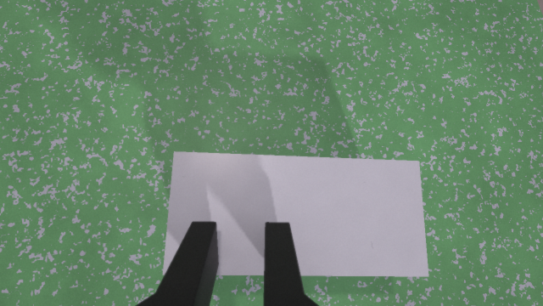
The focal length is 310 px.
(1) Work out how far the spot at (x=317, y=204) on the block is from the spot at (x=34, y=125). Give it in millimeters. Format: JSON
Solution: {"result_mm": 181}
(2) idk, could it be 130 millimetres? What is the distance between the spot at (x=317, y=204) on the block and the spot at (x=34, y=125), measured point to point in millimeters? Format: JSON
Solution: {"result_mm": 181}
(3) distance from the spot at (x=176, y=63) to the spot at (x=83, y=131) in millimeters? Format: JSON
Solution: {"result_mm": 73}
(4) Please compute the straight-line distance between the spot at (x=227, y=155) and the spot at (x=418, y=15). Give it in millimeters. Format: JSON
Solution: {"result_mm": 193}
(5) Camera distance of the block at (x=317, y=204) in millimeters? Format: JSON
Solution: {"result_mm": 136}
